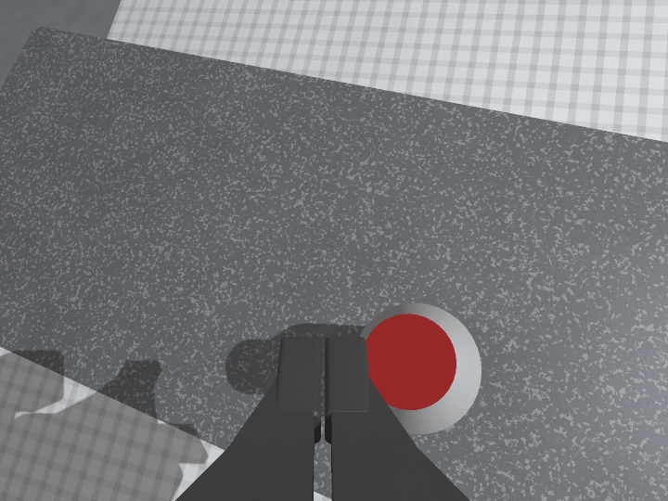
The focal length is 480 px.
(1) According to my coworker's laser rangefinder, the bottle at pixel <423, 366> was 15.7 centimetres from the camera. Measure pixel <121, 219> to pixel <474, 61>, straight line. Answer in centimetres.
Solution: It comes to 28.5 centimetres.
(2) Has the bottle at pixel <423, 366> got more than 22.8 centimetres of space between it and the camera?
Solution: no
